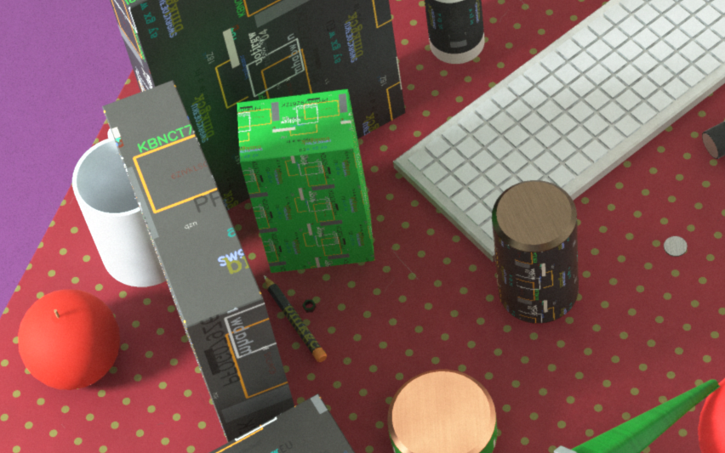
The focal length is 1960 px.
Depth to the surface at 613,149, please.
roughly 168 centimetres
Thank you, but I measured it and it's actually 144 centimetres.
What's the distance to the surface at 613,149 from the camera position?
144 centimetres
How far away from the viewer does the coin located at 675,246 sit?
roughly 140 centimetres
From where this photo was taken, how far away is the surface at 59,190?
roughly 242 centimetres
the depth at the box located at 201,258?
roughly 114 centimetres
